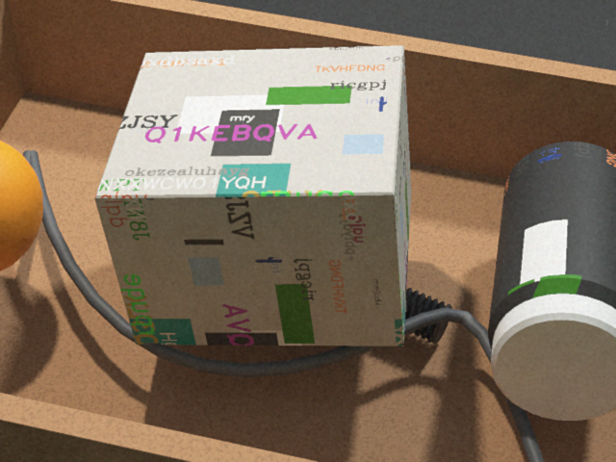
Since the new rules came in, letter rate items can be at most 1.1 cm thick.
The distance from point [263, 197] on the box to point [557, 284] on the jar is 12.1 cm.
